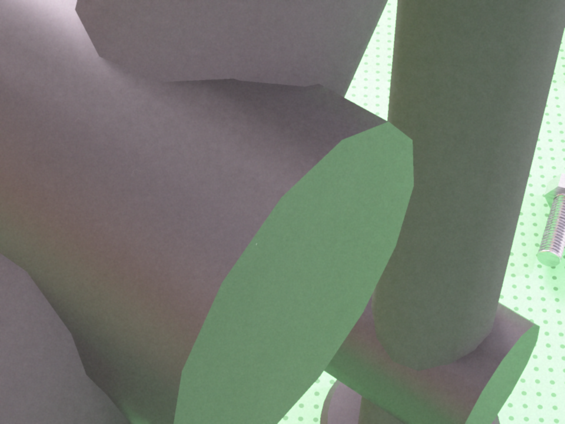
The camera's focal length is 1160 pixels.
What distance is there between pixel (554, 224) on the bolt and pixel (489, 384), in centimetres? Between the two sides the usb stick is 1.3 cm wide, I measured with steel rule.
roughly 24.7 centimetres
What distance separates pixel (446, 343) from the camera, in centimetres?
roughly 53.2 centimetres
